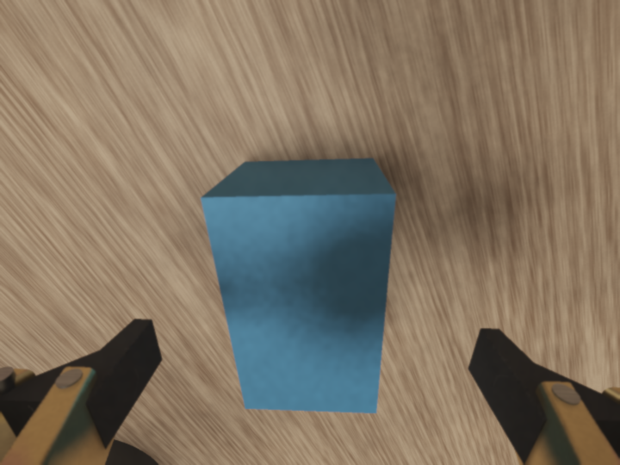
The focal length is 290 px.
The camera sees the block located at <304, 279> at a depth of 9.3 centimeters.
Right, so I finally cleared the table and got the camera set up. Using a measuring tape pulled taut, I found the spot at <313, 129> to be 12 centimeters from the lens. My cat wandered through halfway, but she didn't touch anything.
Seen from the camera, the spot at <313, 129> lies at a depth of 12 centimeters.
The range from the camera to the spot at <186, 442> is 22.4 centimeters.
